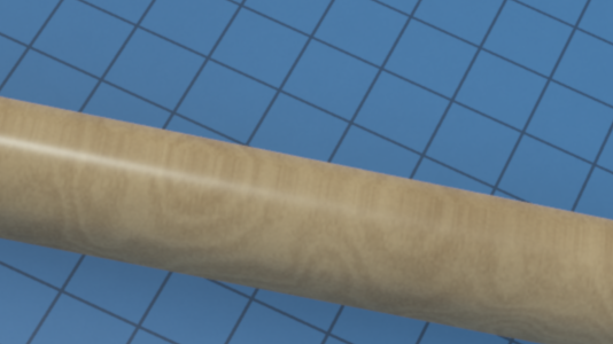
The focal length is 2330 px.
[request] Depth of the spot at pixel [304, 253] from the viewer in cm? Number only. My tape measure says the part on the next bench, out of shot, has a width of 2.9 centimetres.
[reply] 40.8
